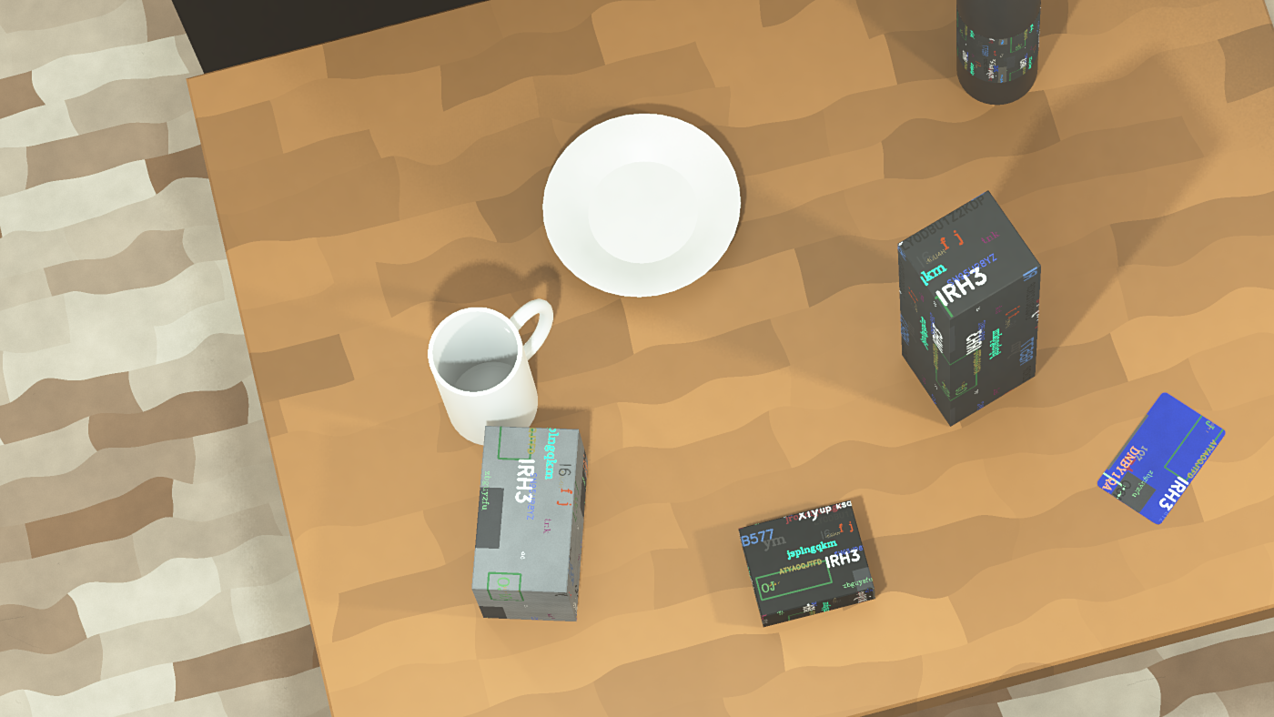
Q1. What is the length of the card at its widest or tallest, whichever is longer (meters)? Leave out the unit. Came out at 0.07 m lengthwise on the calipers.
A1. 0.07

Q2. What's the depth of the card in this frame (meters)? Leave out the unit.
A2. 2.25

